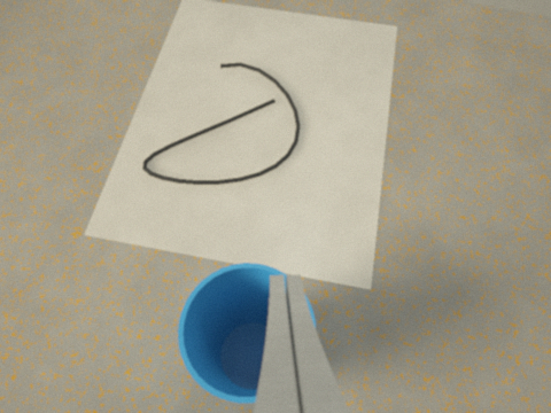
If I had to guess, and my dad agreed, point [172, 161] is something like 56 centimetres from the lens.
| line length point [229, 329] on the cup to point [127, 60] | 31.5 centimetres |
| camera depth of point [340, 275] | 37.8 centimetres |
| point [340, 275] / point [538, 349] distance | 16.1 centimetres |
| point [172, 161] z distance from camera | 42.7 centimetres |
